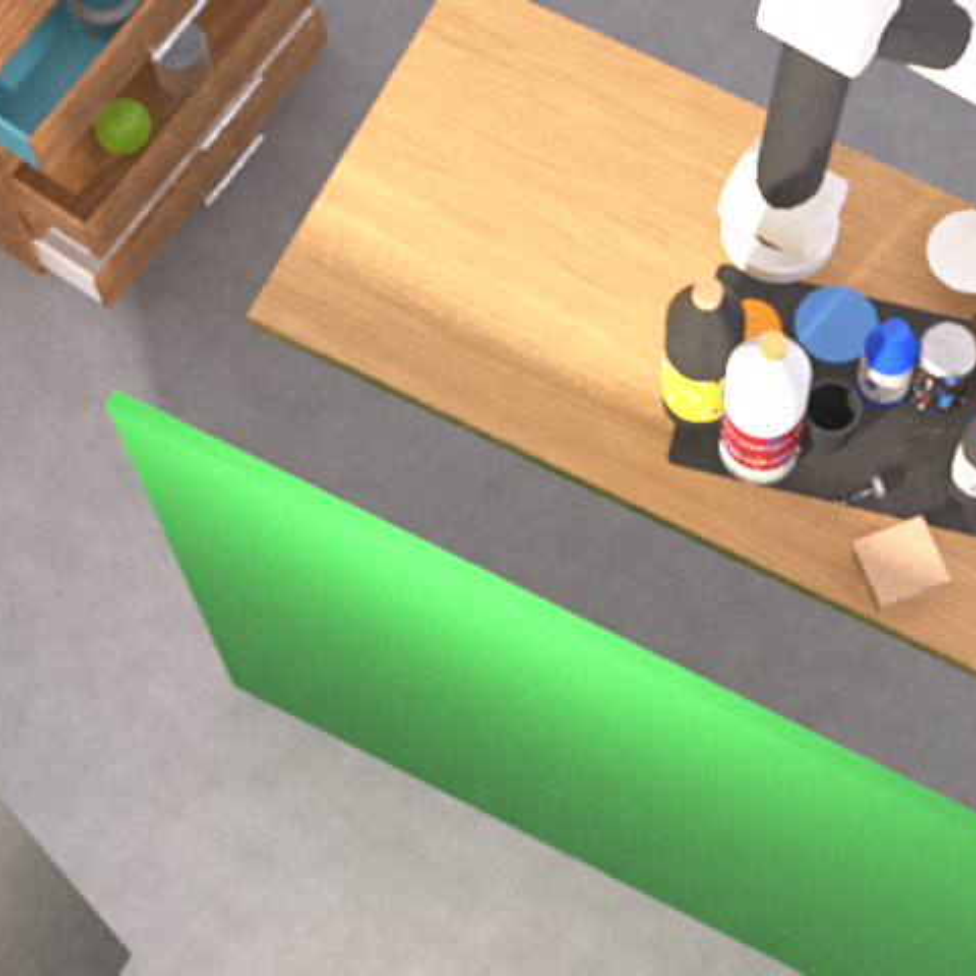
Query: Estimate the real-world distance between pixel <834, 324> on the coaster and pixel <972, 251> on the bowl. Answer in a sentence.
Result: The vector from pixel <834, 324> on the coaster to pixel <972, 251> on the bowl has a length of 19 centimetres.
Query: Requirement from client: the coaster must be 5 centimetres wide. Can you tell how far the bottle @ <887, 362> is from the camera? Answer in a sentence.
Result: The camera sees the bottle @ <887, 362> at a depth of 326 centimetres.
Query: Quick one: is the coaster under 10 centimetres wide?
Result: yep
